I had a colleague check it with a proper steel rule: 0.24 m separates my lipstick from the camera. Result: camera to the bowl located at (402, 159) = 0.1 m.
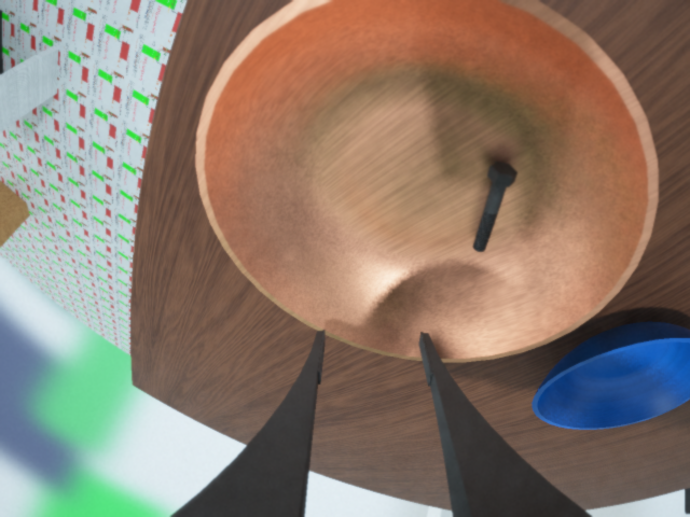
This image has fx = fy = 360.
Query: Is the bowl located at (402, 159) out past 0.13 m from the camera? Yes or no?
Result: no
